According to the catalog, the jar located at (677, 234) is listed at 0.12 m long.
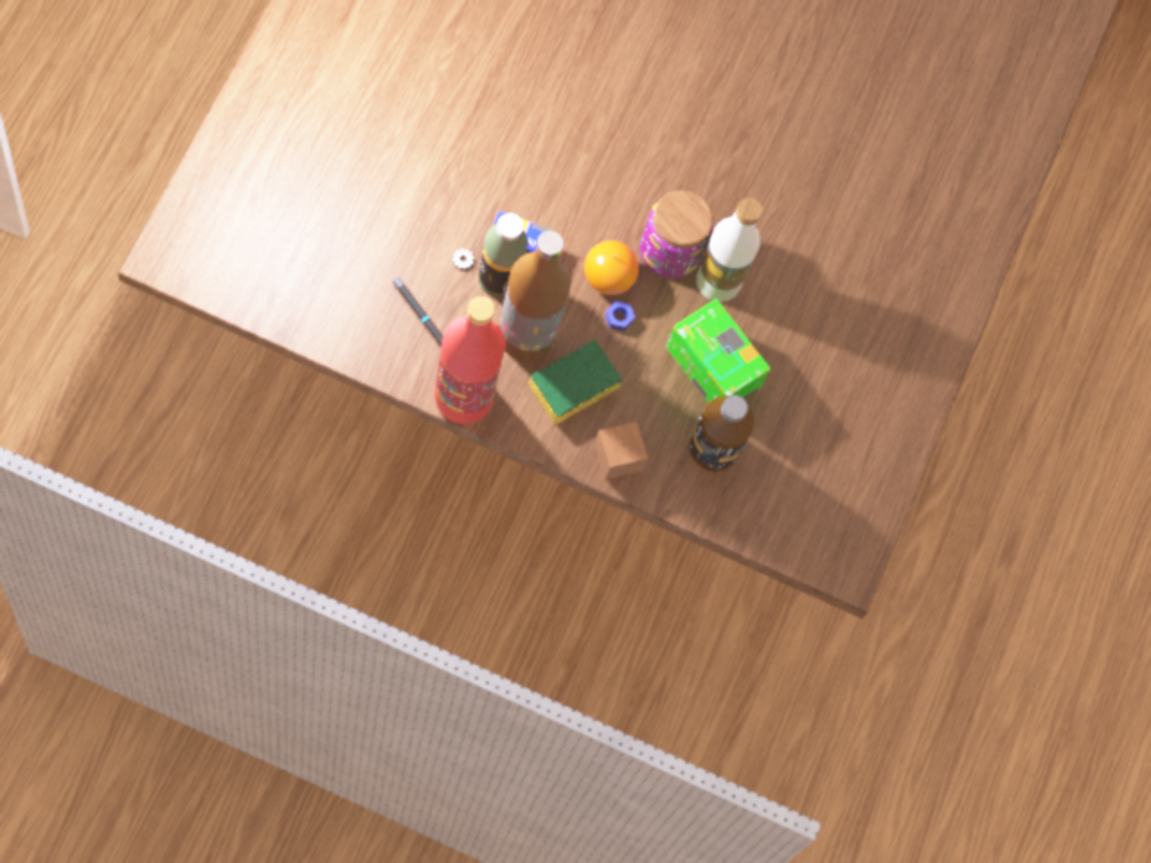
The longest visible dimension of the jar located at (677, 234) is 0.12 m.
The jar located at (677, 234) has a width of 0.08 m.
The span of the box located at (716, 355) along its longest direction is 0.13 m.
